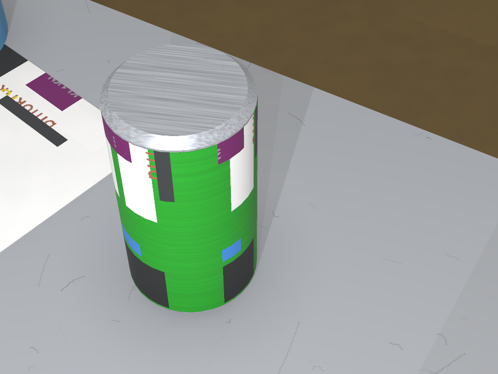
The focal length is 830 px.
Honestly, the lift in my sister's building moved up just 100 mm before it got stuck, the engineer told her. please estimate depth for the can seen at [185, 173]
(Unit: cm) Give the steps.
Actual size ≈ 6.3 cm
Opposite edges: (113, 178), (257, 178)
Size in pixels = 257 − 113 = 144 px
Depth = focal length × actual size / size in pixels = 830 × 6.3 / 144 = 36.3 cm
